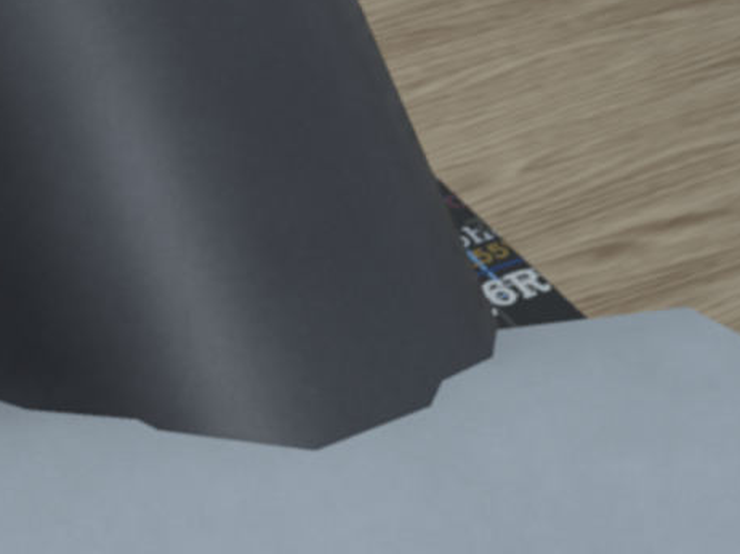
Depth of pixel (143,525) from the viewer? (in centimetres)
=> 22.2 cm
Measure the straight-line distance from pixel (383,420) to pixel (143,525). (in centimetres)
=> 3.3 cm
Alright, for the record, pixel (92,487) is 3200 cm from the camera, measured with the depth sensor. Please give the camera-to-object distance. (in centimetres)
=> That 3200 cm doesn't fit this picture. I'd estimate 22.6 cm.
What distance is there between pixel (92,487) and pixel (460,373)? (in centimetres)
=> 4.9 cm
